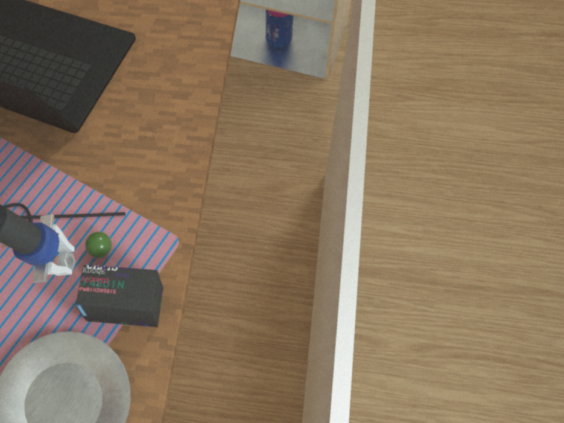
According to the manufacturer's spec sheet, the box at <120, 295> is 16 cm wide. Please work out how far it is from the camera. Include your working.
Physical size = 16.0 cm (as stated)
Edge pixels: (77, 292), (161, 299)
Apparent size = sqrt((161 - 77)^2 + (299 - 292)^2) = 84 px
Focal length: about 700 px
Depth = focal length * physical size / apparent size = 700 * 16.0 / 84 = 133.3 cm
